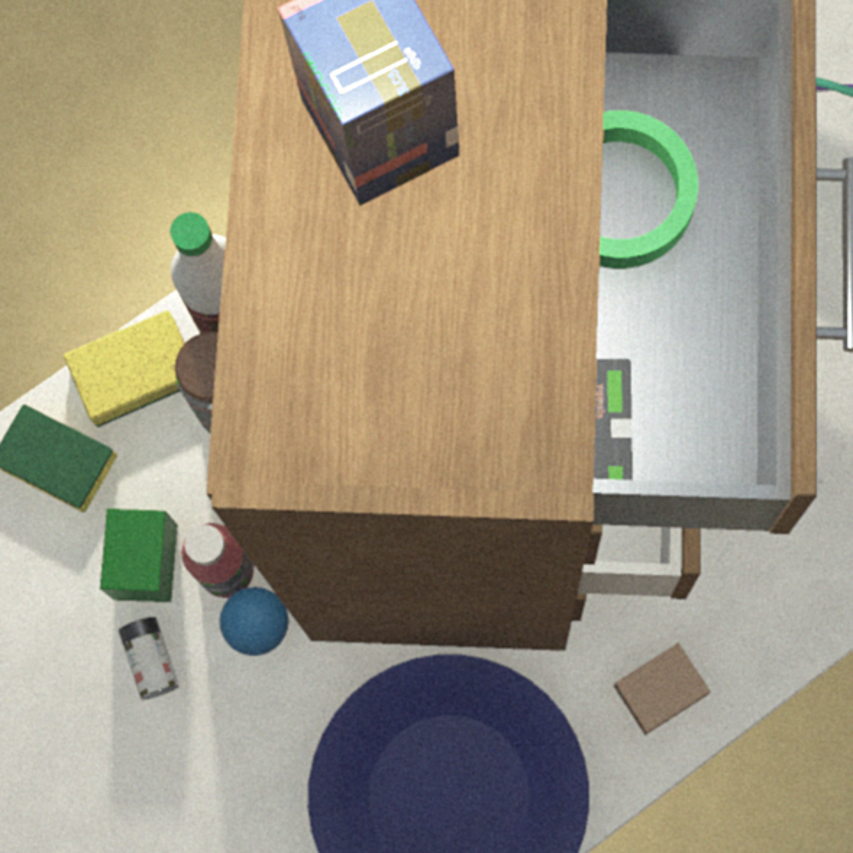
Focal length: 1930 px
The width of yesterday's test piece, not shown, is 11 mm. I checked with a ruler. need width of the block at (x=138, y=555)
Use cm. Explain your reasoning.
Distance from the camera ≈ 158.4 cm
Edge pixels: (103, 552), (174, 558)
Span in the image = sqrt((174 - 103)^2 + (558 - 552)^2) = 71 px
Actual span = distance from the camera * span in the image / focal length = 158.4 * 71 / 1930 = 5.8 cm
